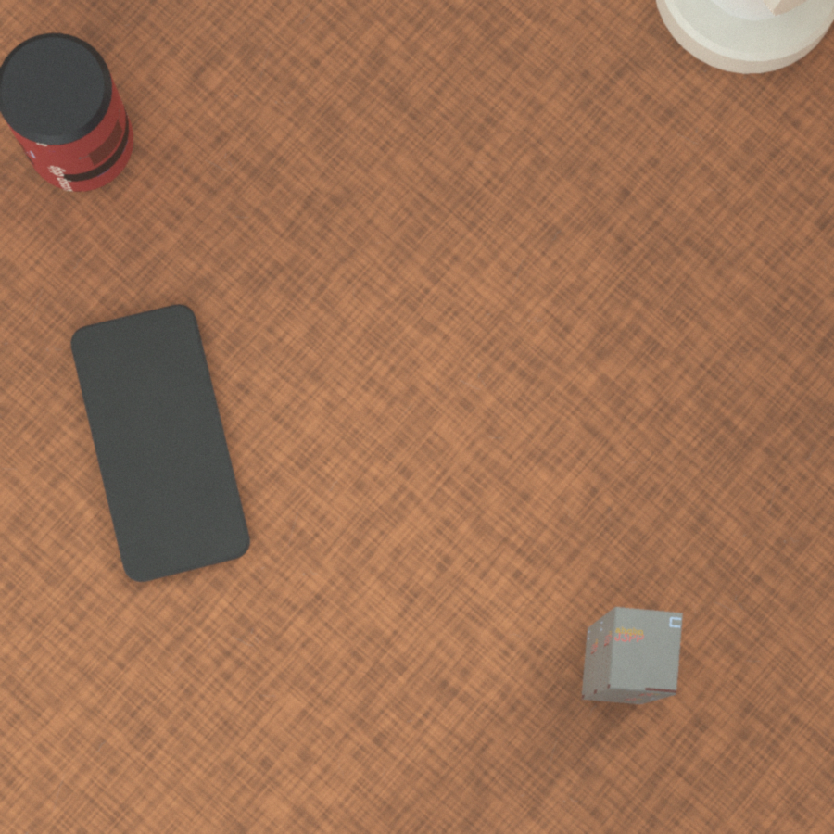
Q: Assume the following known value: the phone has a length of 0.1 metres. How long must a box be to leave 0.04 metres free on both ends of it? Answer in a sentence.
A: That comes to 0.18 metres.
